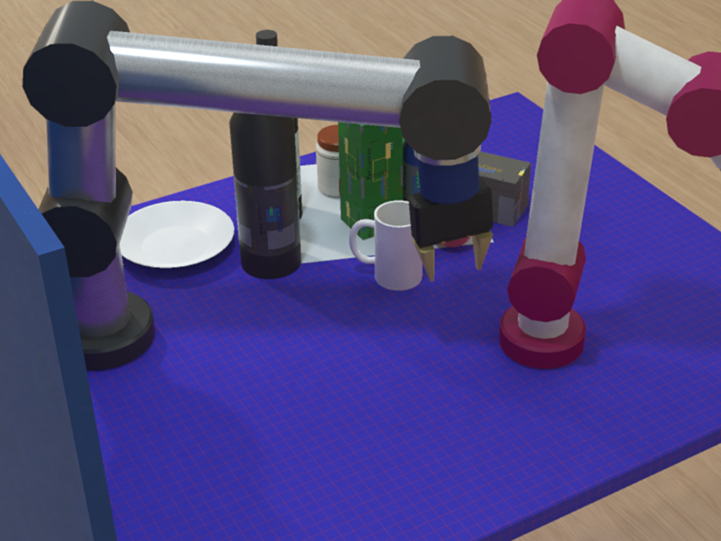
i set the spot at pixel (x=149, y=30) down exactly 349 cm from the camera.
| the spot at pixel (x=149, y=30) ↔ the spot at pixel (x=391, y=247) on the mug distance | 222 cm |
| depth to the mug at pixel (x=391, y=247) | 145 cm |
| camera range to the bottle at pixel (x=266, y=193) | 143 cm |
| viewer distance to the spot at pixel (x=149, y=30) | 349 cm |
